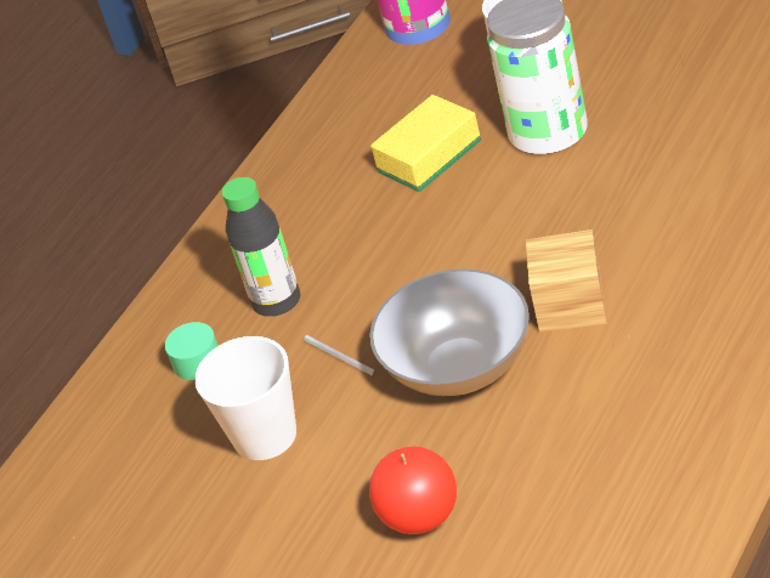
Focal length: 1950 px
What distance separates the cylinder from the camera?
5.6 feet
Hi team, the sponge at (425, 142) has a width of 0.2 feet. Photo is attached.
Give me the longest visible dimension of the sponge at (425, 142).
0.3 feet
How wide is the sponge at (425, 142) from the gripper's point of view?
0.2 feet
